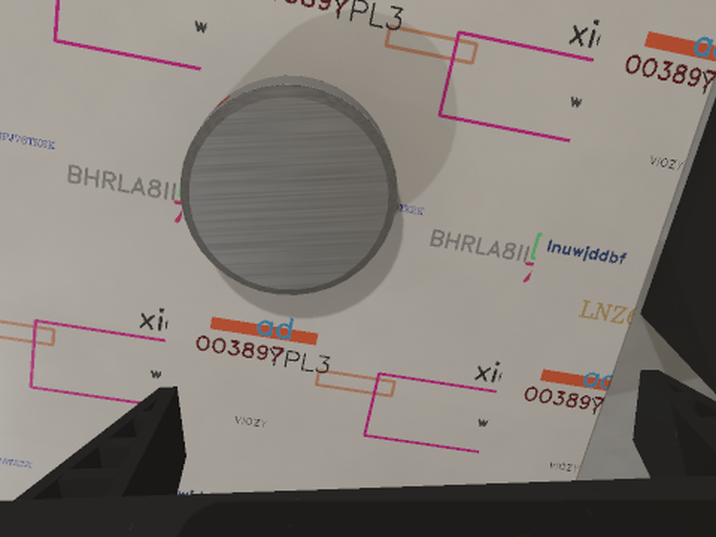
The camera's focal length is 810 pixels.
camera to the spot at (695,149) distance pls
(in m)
The camera sees the spot at (695,149) at a depth of 1.022 meters.

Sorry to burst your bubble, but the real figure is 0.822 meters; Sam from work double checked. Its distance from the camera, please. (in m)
The distance between the lens and the spot at (695,149) is 0.822 meters.

